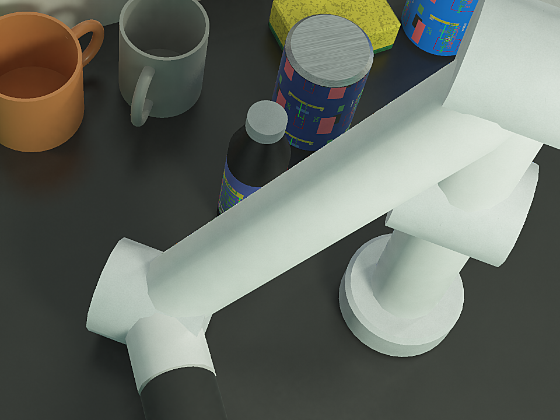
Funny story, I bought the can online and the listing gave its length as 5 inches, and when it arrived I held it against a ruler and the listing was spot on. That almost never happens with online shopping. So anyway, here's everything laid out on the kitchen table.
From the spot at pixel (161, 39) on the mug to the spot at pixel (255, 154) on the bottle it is 9 inches.
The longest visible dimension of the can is 5 inches.
